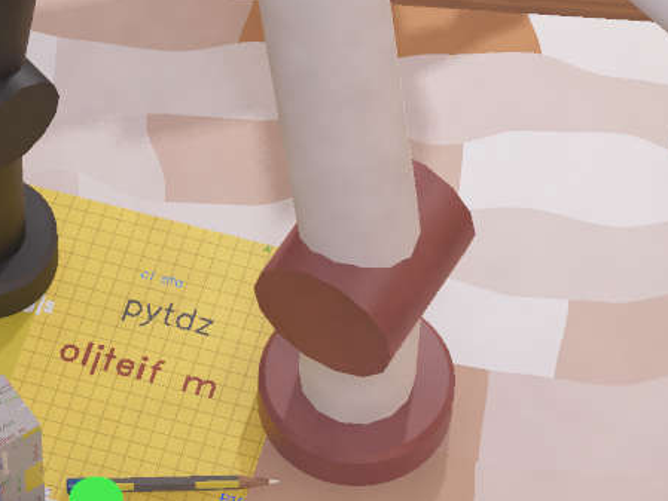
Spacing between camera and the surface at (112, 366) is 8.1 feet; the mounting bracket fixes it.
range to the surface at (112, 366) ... 8.1 feet
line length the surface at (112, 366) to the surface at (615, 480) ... 1 foot
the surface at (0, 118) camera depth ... 7.6 feet
